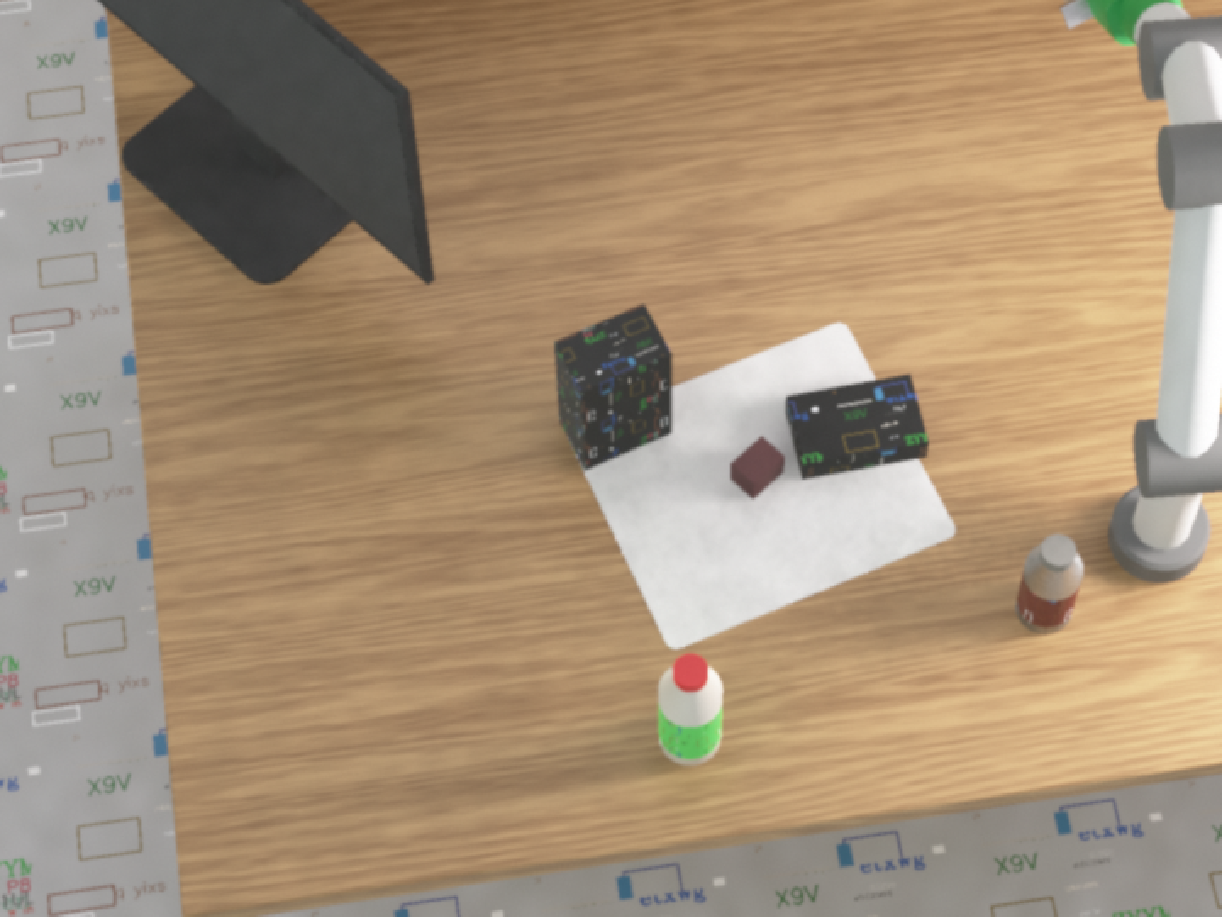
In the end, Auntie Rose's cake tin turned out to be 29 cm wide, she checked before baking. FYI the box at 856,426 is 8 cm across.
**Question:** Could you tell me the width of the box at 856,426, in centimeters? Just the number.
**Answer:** 8

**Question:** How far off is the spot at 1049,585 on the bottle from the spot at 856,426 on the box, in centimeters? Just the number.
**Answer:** 26

